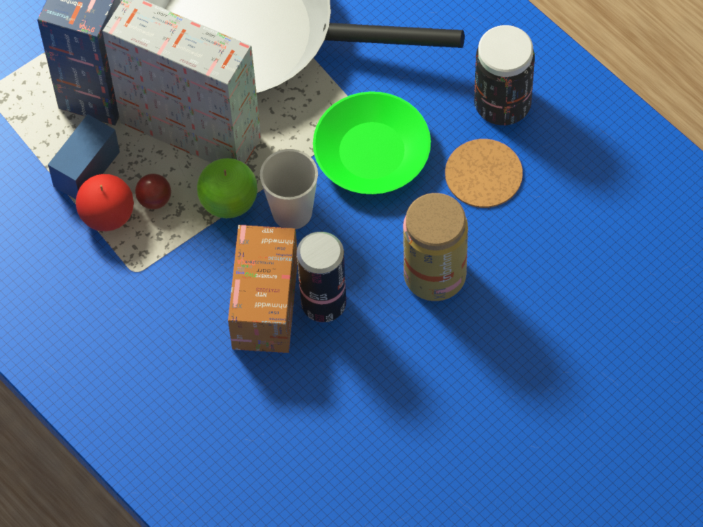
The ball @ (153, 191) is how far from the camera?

I'd say 3.1 metres.

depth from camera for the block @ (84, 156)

Looks like 3.11 metres.

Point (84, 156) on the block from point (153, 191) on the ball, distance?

Roughly 0.09 metres.

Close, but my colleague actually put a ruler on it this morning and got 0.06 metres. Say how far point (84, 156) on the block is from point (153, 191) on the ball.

I get 0.06 metres.

